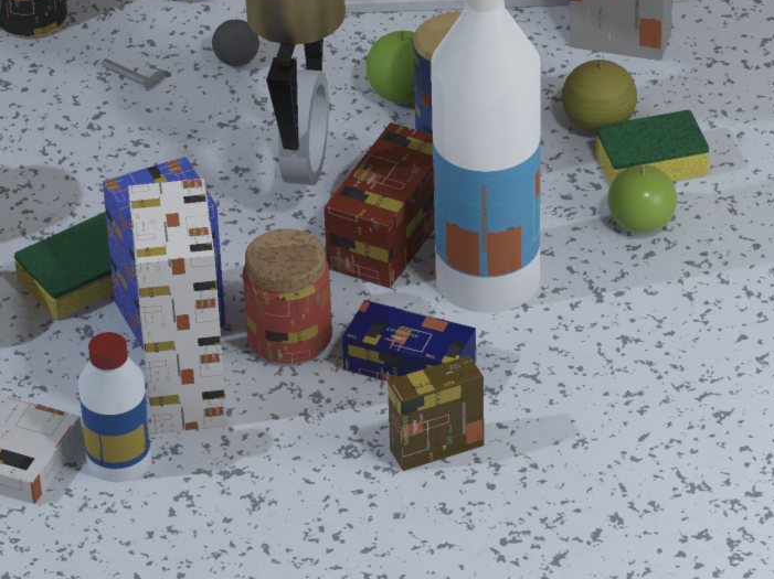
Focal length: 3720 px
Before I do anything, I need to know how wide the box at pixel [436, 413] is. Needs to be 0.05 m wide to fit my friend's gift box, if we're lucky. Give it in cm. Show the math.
Depth ≈ 295.9 cm
Endpoints: (389, 427), (483, 398)
Apparent span = √((483 - 389)² + (427 - 398)²) = 98 px
Real span = depth · apparent span / focal length = 295.9 · 98 / 3720 = 7.8 cm
